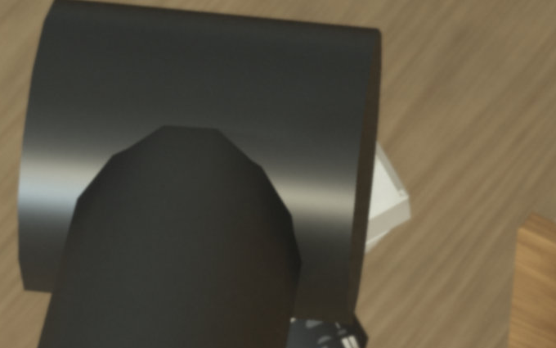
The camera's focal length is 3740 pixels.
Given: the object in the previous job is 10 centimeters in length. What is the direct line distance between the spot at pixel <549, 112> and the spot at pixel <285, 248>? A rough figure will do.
Approximately 71 centimeters

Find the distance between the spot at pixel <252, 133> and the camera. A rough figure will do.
Approximately 112 centimeters

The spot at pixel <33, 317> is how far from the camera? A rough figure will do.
Approximately 172 centimeters

